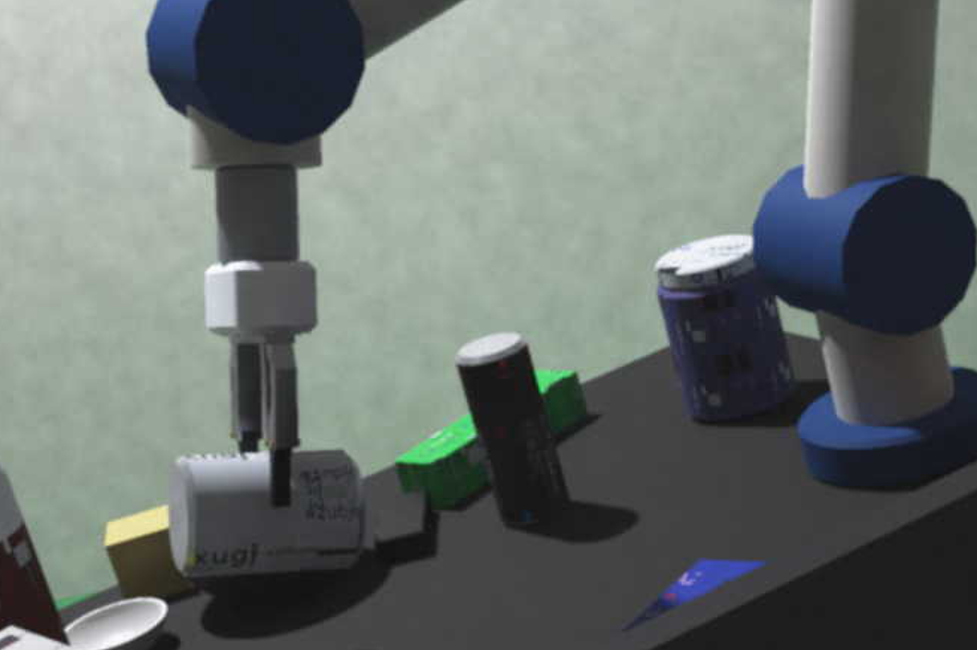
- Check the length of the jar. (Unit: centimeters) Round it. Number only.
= 14
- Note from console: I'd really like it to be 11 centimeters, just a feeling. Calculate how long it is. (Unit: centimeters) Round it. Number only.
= 14
